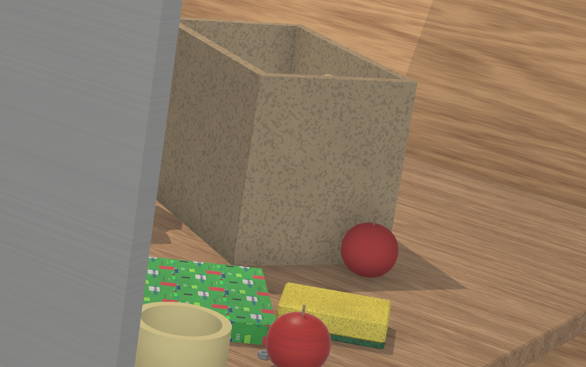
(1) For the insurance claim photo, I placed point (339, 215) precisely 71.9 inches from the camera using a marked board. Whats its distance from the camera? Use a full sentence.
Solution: Seen from the camera, point (339, 215) lies at a depth of 71.9 inches.
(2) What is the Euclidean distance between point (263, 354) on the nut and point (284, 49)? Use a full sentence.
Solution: Point (263, 354) on the nut and point (284, 49) are 24.6 inches apart.
